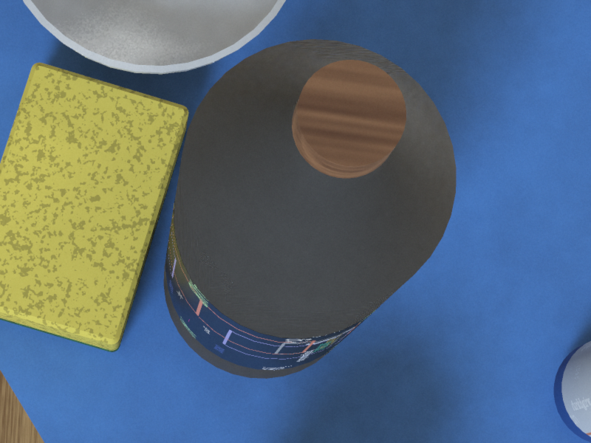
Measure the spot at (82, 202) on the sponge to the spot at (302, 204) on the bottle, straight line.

approx. 255 millimetres

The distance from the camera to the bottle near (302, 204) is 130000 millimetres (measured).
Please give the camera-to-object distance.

It looks closer to 503 millimetres, so I'd double-check that 130000 millimetres.

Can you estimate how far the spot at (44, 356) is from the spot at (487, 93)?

approx. 236 millimetres

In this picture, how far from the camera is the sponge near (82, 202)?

approx. 741 millimetres

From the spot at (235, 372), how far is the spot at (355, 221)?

approx. 263 millimetres

